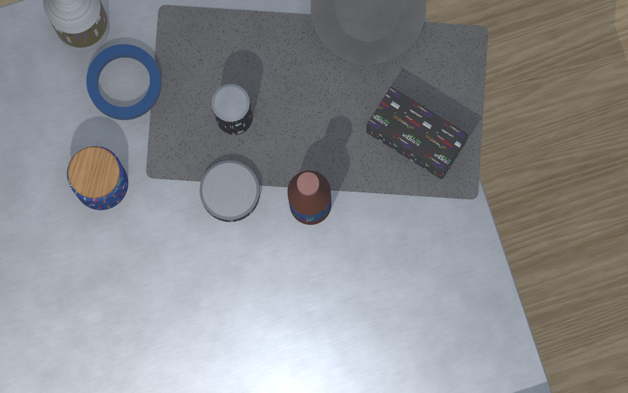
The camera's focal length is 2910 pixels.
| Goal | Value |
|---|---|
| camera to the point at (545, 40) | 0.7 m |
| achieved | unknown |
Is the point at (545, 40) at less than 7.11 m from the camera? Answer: Yes
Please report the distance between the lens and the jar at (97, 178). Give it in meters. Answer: Maybe 4.03 m.
